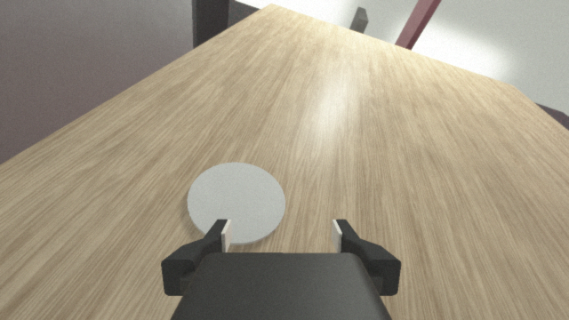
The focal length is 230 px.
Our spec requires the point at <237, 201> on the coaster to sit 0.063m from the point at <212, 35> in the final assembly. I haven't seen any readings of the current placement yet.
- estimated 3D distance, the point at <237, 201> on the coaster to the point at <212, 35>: 2.685m
